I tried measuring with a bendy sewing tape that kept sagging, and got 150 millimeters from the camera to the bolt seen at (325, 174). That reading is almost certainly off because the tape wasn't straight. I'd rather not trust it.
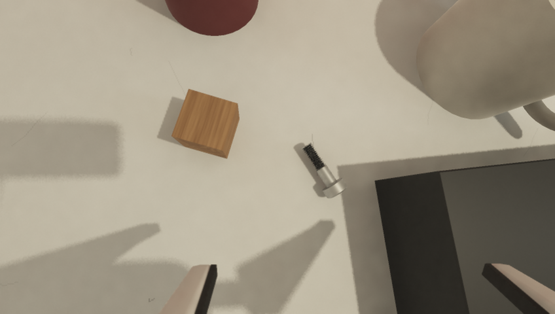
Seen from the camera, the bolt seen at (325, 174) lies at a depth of 160 millimeters.
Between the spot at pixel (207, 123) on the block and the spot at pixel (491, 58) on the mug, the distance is 164 millimeters.
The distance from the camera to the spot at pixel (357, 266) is 163 millimeters.
